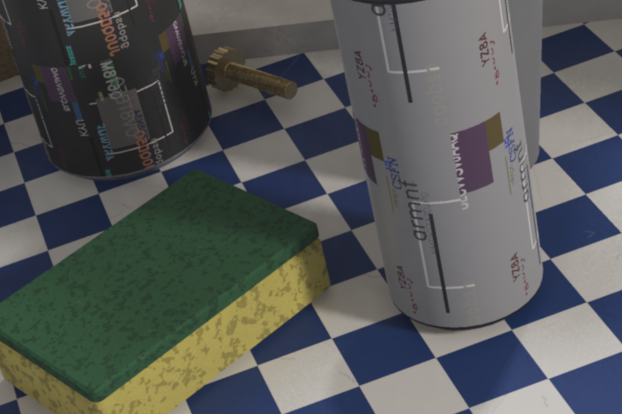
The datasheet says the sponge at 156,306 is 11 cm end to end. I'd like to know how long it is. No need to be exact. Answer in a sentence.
No need to estimate: it's 11 cm.
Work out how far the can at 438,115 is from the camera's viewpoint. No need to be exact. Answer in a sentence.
The camera is 48 cm from the can at 438,115.
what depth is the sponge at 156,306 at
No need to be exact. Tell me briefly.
Depth: 53 cm.
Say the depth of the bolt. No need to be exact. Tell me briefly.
68 cm.
